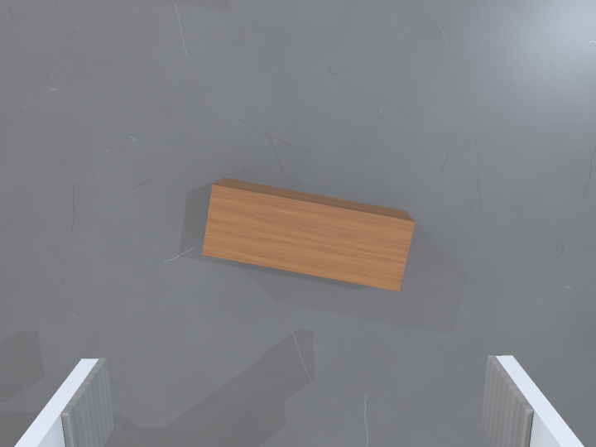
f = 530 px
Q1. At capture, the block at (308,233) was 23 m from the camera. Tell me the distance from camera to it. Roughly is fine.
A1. Roughly 0.2 m. The 23 m figure must have the wrong number or unit.

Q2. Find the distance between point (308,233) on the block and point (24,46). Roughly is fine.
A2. 0.14 m

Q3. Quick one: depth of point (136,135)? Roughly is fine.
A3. 0.22 m

